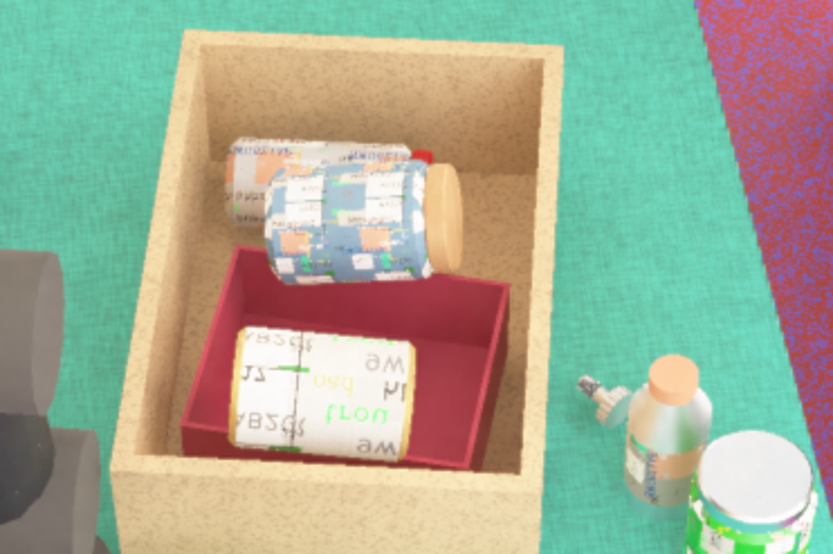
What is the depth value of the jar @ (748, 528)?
1.75 m
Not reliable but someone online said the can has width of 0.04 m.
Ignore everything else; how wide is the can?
0.07 m
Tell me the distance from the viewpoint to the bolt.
1.91 m
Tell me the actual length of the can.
0.11 m
